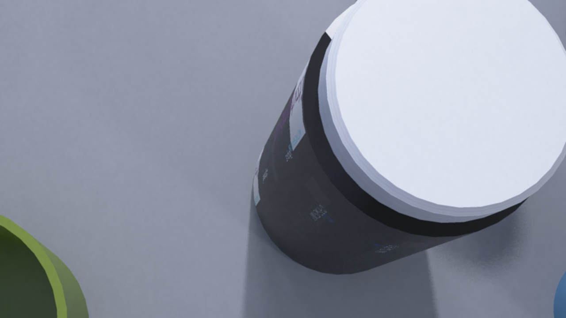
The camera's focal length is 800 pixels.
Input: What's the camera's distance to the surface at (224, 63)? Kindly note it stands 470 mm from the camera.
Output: 470 mm
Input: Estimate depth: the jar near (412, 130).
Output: 265 mm
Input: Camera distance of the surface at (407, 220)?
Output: 281 mm
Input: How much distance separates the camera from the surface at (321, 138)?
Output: 283 mm
